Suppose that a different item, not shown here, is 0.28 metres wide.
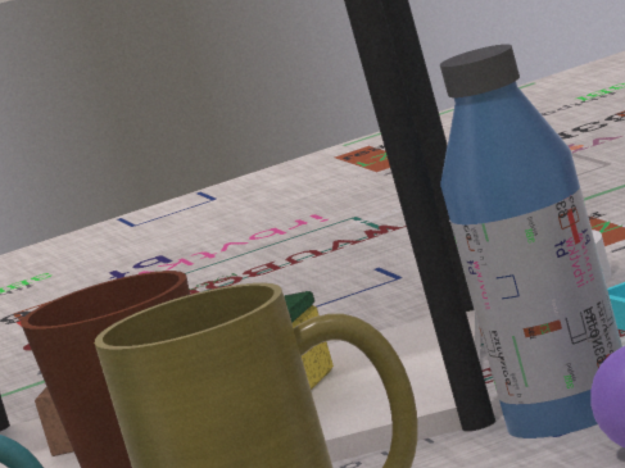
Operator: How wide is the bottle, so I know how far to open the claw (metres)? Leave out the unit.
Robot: 0.05
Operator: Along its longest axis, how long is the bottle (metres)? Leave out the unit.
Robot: 0.16
